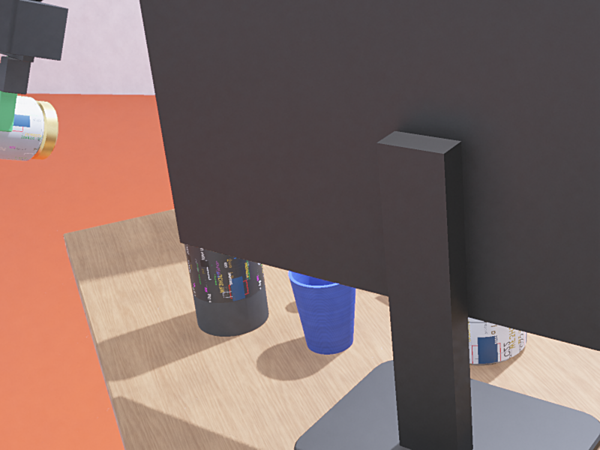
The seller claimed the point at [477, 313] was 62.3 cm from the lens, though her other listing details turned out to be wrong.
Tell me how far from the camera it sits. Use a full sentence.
The distance from the camera to the point at [477, 313] is 80.7 cm.
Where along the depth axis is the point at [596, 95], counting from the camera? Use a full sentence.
Relative to the camera, the point at [596, 95] sits at a depth of 67.6 cm.
